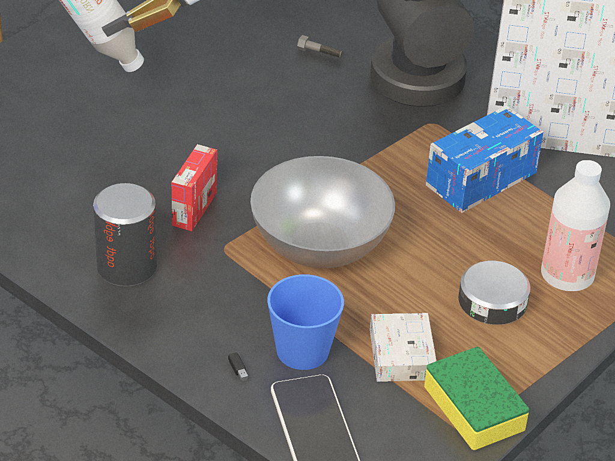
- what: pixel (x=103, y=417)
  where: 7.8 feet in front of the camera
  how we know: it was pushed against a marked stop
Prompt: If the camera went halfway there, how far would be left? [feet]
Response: 3.9 feet

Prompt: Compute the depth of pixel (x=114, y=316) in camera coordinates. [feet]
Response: ~5.8 feet

